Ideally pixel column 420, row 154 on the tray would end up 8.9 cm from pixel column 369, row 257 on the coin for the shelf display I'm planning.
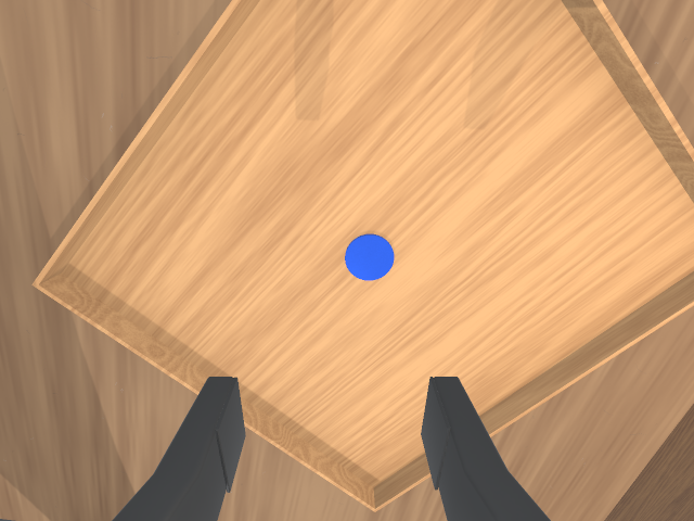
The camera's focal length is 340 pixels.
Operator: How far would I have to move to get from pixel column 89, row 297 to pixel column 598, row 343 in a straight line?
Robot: A straight line from pixel column 89, row 297 to pixel column 598, row 343 would be 28.1 cm long.
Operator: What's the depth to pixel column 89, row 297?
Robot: Pixel column 89, row 297 sits 18.4 cm from the camera.
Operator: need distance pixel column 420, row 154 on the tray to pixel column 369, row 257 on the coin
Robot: Between pixel column 420, row 154 on the tray and pixel column 369, row 257 on the coin, the distance is 5.6 cm.
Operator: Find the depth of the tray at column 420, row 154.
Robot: Relative to the camera, the tray at column 420, row 154 sits at a depth of 16 cm.
